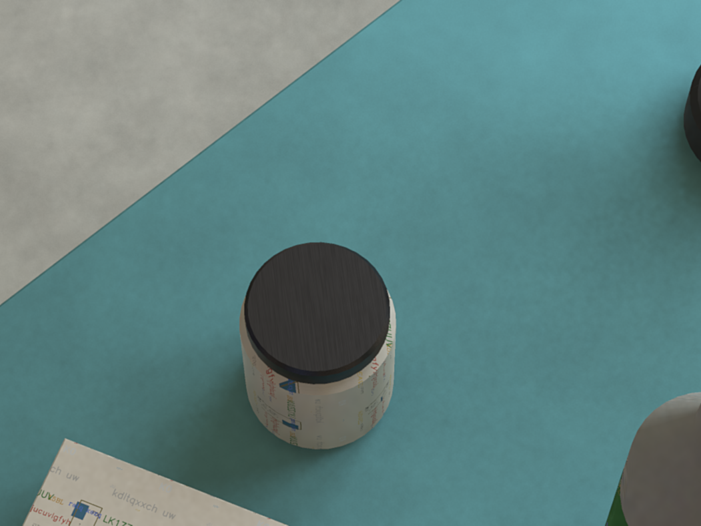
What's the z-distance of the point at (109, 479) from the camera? It's about 1166 millimeters away.
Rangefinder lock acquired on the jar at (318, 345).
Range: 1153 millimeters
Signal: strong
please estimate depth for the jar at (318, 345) That's 1153 millimeters.
